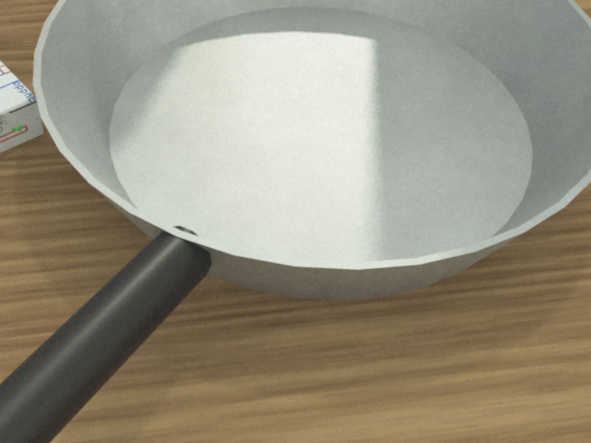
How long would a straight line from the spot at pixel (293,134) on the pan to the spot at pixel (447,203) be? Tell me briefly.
~7.5 cm
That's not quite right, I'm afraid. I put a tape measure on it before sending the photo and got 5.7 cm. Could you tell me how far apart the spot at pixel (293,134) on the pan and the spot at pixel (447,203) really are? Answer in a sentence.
It comes to 5.7 cm.
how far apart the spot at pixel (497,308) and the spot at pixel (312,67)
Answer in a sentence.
I get 11.8 cm.
